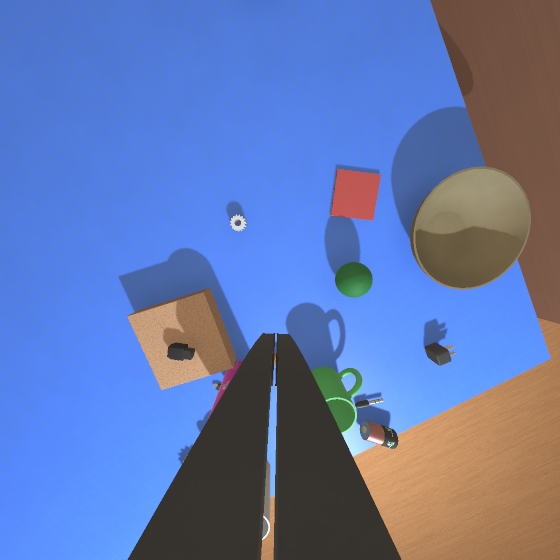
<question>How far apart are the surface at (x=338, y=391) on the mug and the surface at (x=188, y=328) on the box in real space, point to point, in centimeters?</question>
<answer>around 26 centimeters</answer>
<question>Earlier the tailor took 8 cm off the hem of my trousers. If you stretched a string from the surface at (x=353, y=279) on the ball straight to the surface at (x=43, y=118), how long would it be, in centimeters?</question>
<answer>around 52 centimeters</answer>
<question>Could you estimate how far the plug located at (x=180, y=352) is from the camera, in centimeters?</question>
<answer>around 31.7 centimeters</answer>
